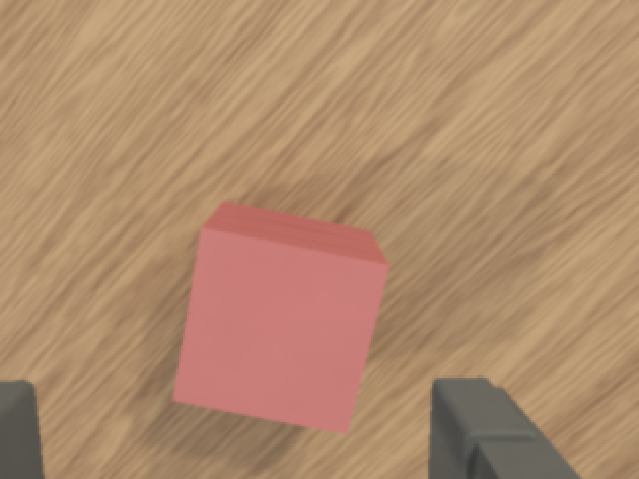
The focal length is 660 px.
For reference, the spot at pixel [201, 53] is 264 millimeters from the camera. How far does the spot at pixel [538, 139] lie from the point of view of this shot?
274 millimeters
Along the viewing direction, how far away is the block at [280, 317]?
221 millimeters
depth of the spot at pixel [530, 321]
289 millimeters
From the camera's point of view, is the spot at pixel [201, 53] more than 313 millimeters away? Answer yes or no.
no
